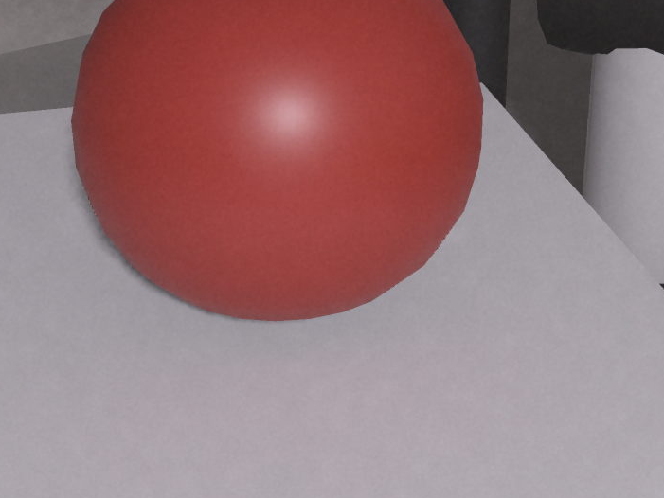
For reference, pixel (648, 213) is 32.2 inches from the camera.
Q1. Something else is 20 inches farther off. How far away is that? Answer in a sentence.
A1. That comes to 52.2 inches.

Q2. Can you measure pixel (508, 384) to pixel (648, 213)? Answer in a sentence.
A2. It comes to 21.9 inches.

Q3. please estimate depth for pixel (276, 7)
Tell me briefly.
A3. 10.4 inches from the camera.

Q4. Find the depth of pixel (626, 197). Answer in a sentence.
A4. That's 32.3 inches.

